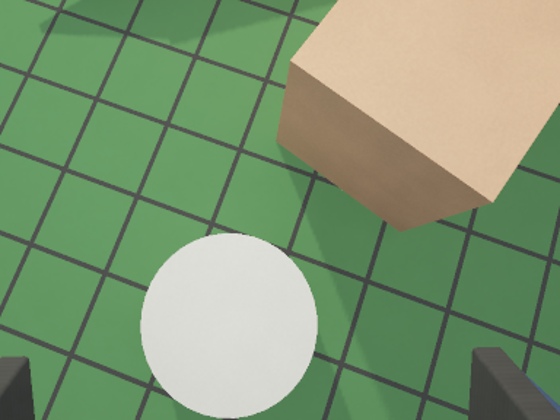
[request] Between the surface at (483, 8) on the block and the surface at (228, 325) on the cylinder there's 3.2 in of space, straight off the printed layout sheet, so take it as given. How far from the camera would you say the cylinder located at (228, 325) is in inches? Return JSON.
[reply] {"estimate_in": 4.7}
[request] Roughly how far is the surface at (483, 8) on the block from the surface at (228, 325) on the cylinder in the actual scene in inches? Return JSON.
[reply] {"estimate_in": 3.2}
